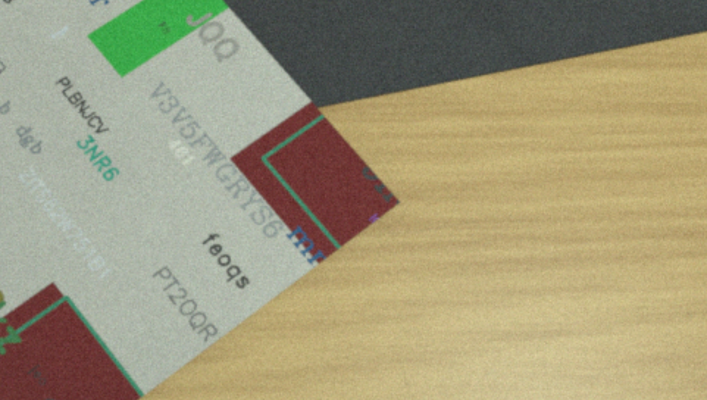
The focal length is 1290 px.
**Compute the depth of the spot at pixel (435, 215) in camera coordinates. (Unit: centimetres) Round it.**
62

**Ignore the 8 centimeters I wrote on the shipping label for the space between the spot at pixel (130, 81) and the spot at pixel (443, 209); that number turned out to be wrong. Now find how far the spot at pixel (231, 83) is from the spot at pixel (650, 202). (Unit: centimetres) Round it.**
21

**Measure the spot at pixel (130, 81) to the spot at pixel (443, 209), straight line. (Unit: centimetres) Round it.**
16

